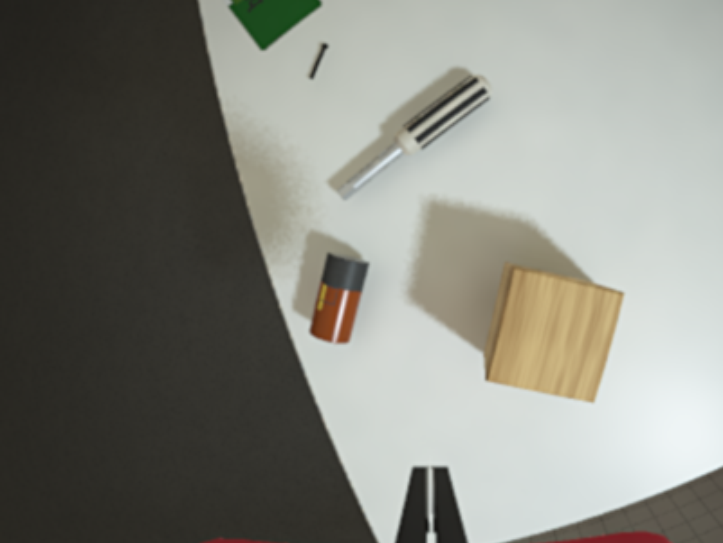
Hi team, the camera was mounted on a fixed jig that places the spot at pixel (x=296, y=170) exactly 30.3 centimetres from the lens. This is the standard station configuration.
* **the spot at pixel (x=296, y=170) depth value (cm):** 30.3
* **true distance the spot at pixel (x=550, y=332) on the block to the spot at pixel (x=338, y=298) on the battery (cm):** 12.6
